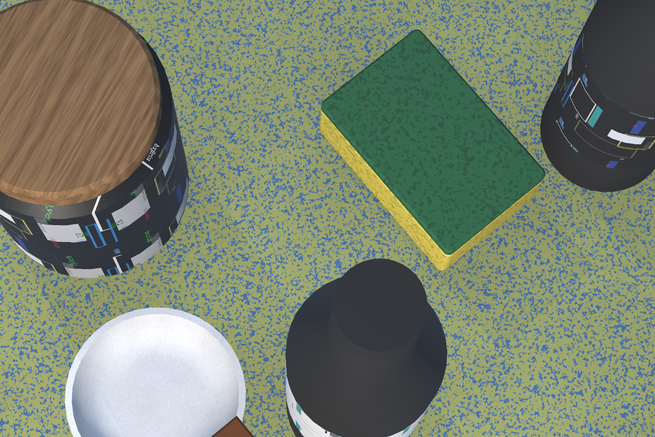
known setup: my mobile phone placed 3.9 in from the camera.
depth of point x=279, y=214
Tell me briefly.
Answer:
Measured from the camera, point x=279, y=214 is 30 in away.
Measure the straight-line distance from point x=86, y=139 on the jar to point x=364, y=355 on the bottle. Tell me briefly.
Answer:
Going straight from point x=86, y=139 on the jar to point x=364, y=355 on the bottle covers 6.4 in.
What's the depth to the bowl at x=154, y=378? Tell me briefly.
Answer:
The depth of the bowl at x=154, y=378 is 29.1 in.
